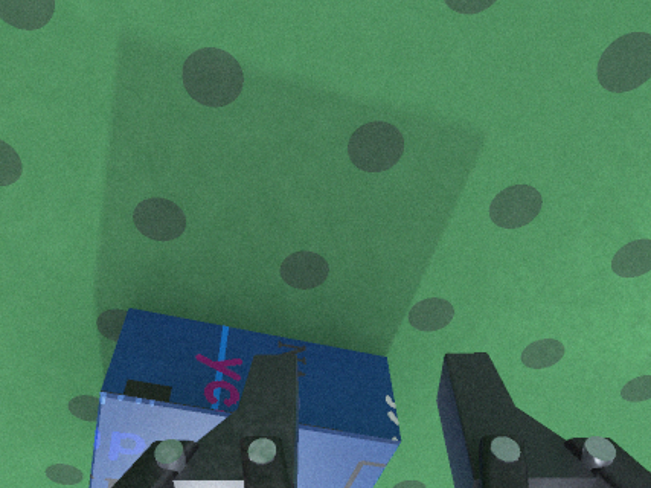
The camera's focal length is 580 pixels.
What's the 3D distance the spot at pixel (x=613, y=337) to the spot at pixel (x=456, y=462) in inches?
~4 inches
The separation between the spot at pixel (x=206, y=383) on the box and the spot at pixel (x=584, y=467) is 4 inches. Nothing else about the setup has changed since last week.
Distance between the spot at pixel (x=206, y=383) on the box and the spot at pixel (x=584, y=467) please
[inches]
4 inches
